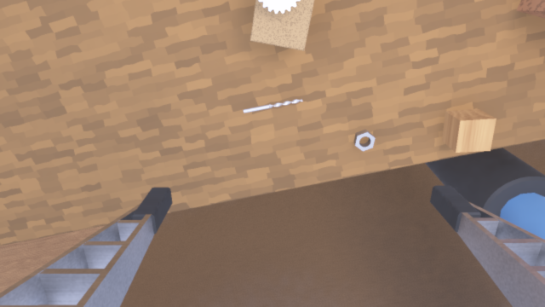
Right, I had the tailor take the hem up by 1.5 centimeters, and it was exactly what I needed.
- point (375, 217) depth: 75 centimeters
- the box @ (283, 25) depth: 27 centimeters
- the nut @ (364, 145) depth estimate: 37 centimeters
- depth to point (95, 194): 42 centimeters
